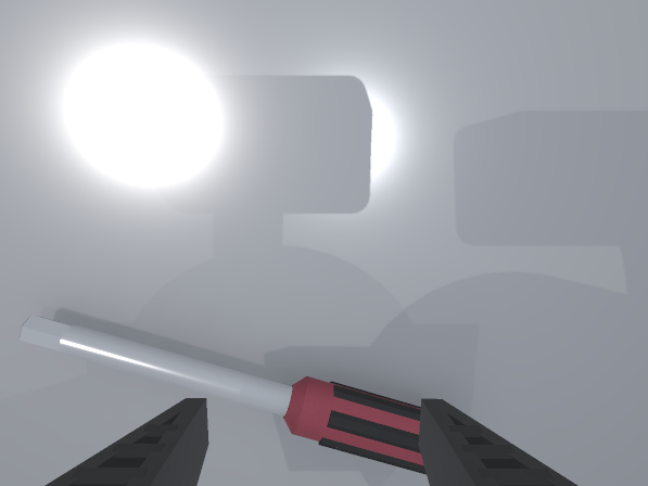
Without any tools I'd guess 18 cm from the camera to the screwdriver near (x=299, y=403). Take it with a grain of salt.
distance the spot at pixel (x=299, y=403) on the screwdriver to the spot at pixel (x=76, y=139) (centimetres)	8.4
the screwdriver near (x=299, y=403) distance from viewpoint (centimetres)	10.4
